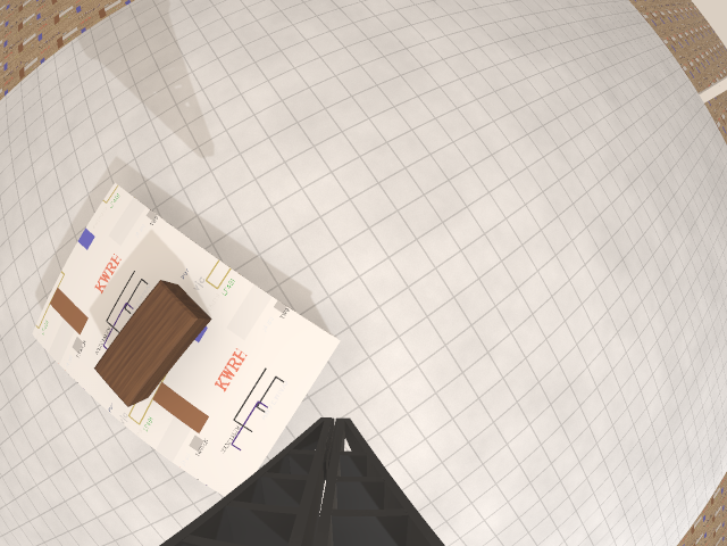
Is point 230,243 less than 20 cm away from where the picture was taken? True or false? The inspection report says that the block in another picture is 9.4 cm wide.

False

